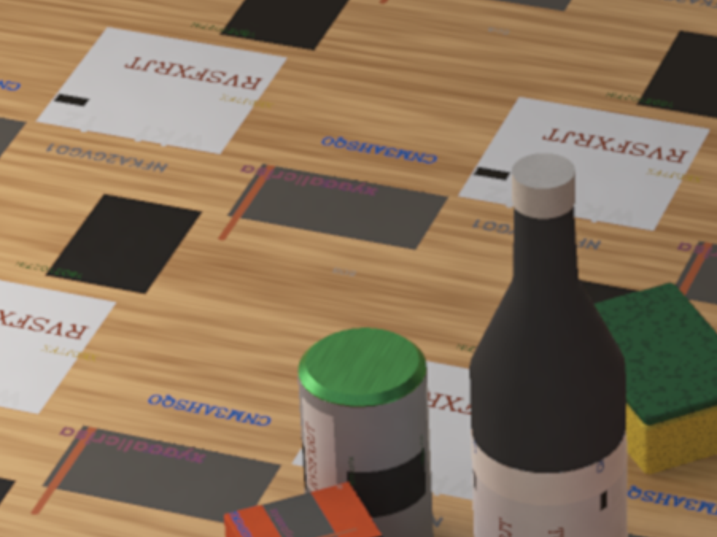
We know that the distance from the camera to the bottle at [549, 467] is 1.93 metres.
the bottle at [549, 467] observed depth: 1.93 metres.
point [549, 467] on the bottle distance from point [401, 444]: 0.12 metres.
